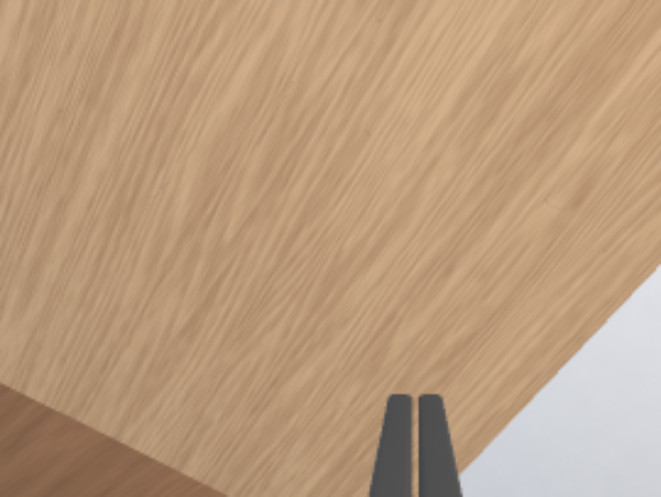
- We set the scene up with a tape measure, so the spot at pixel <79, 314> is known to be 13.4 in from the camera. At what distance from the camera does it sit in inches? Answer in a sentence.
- It's 13.4 in, as stated.
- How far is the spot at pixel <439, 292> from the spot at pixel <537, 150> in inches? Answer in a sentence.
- I get 3.3 in.
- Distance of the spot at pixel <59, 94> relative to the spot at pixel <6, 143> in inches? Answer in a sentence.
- It comes to 1.5 in.
